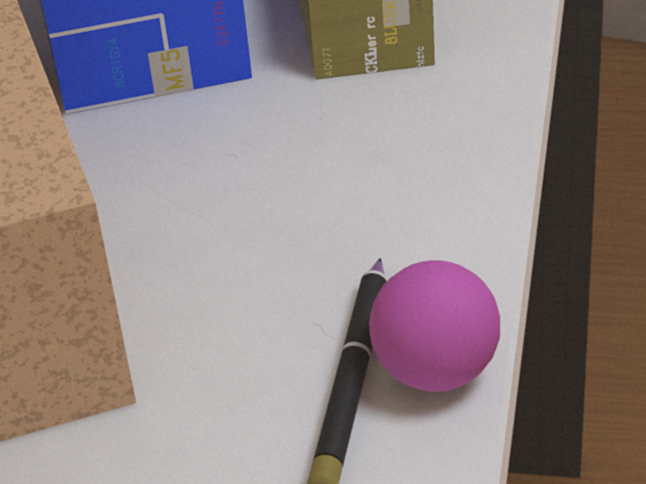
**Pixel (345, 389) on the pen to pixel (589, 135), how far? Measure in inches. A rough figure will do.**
28 in

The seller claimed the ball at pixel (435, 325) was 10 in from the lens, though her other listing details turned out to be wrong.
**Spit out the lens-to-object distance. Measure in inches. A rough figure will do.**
19 in

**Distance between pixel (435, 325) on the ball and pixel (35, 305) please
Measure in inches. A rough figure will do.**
5 in

